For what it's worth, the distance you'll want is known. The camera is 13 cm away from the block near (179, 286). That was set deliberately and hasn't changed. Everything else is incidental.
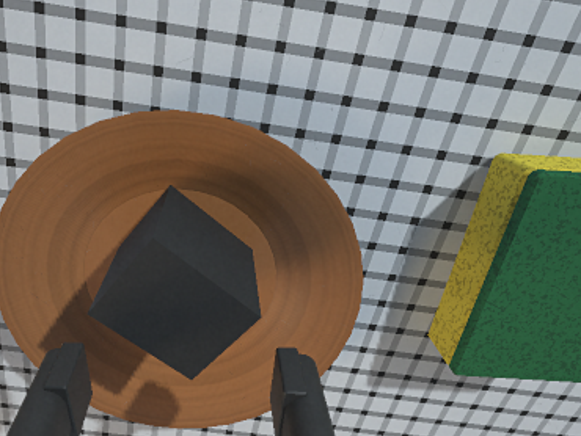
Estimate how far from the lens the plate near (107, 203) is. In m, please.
0.166
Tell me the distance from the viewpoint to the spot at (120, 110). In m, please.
0.159
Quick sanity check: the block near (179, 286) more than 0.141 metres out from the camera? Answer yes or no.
No
